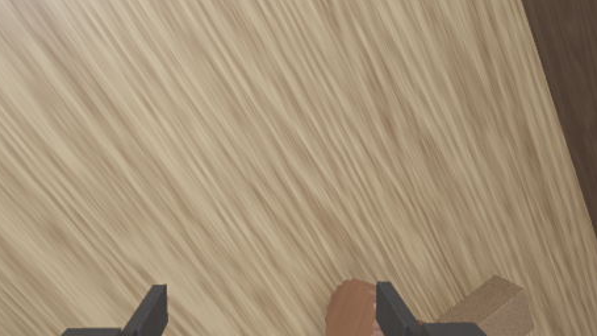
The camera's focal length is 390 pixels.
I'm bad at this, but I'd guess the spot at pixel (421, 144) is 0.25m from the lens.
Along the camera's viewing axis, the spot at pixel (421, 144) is 0.276m out.
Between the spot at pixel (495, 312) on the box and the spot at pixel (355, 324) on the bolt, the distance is 0.124m.
